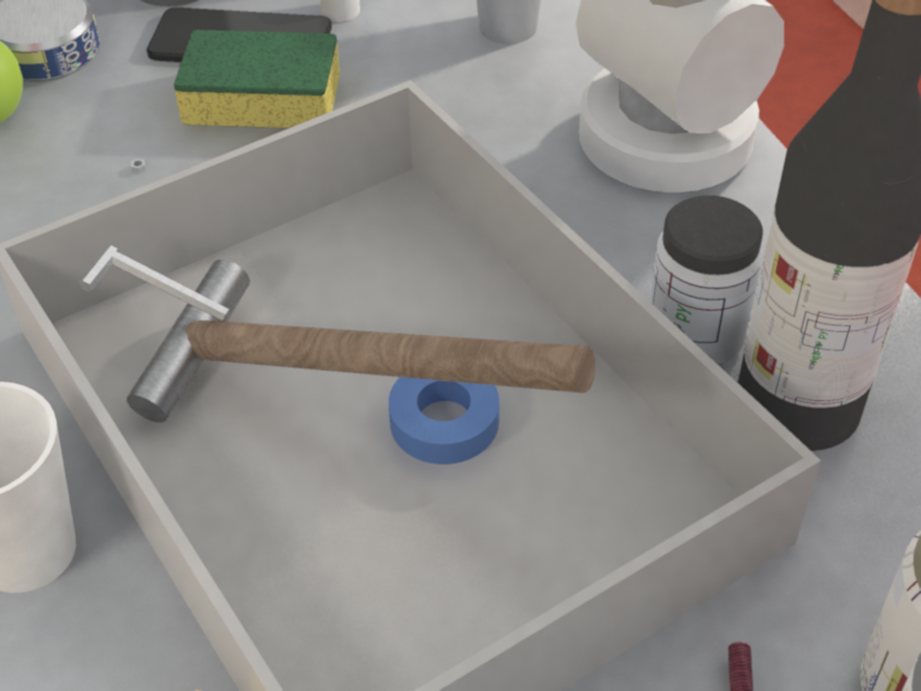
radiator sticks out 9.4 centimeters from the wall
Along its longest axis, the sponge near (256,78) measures 12 centimeters.
